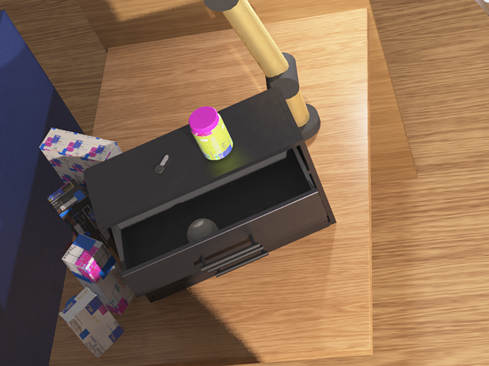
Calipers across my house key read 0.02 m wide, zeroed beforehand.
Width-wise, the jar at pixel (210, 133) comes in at 0.07 m.
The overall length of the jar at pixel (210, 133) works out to 0.12 m.
